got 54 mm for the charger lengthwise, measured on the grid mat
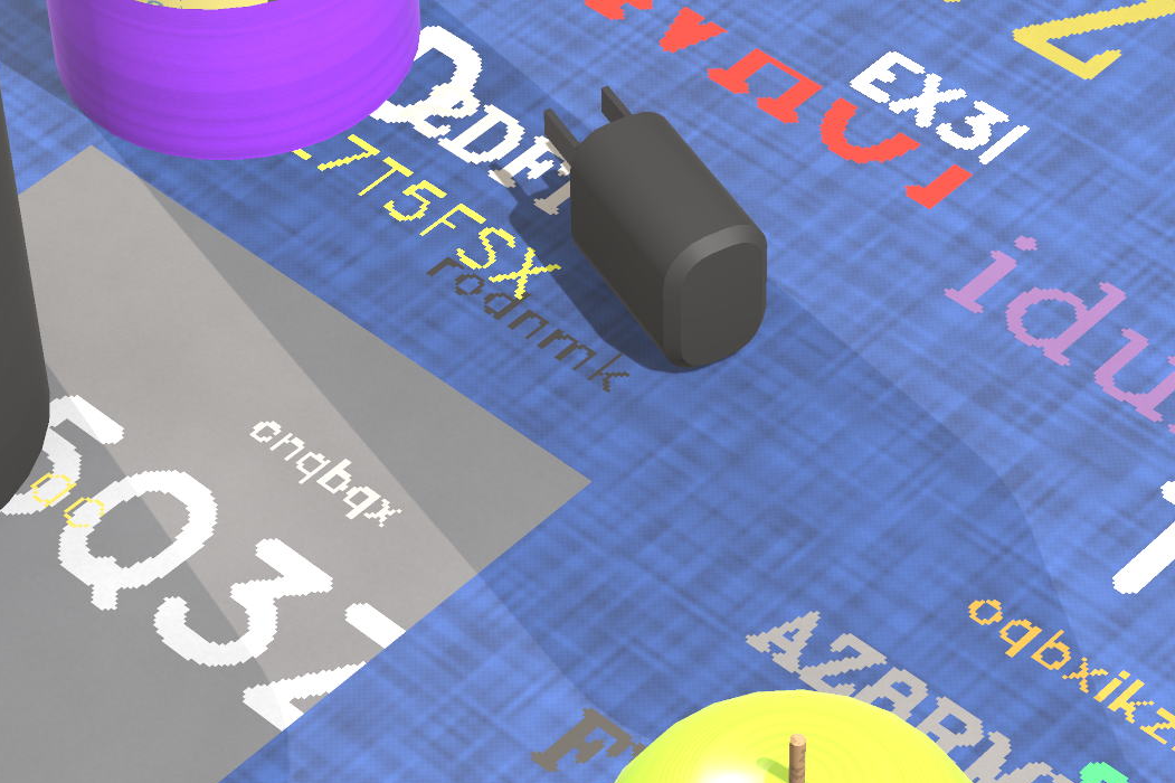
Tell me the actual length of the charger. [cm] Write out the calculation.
Actual size ~ 5.4 cm, as given
No estimate is needed, so the answer is 5.4 cm.
